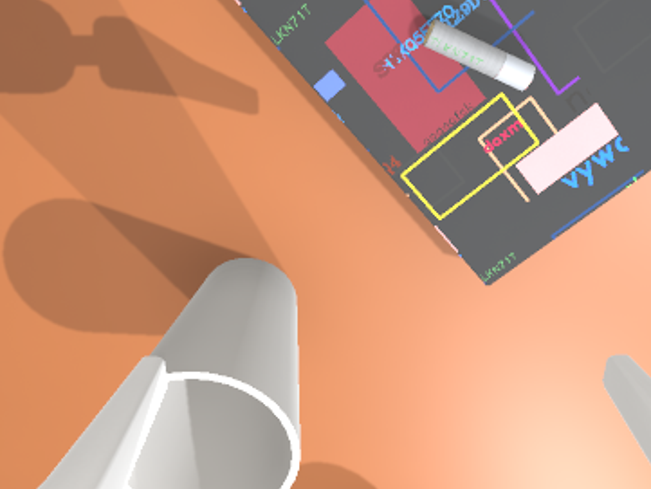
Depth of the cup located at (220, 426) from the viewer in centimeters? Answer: The camera is 27.2 centimetres from the cup located at (220, 426).
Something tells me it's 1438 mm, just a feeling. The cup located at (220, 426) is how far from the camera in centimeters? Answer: Its depth is about 27.2 centimetres.
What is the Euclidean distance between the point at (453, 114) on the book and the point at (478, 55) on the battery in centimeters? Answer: 2.8 centimetres
